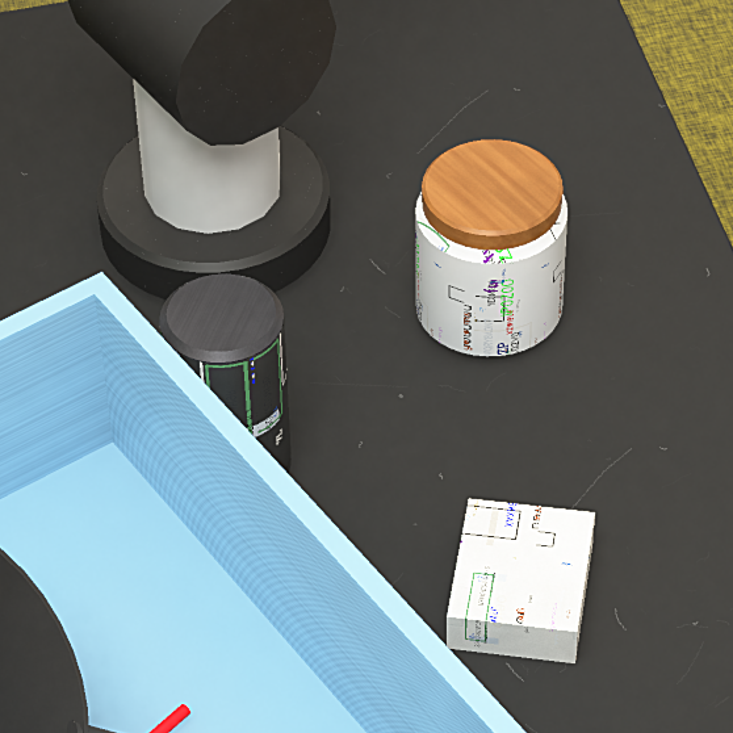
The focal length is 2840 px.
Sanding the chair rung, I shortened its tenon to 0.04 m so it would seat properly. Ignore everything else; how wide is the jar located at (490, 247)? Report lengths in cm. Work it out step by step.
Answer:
Distance from the camera ≈ 159.6 cm
Opposite edges: (417, 247), (565, 247)
Size in the image = 565 − 417 = 148 px
True size = distance from the camera × size in the image ÷ focal length = 159.6 × 148 ÷ 2840 = 8.3 cm
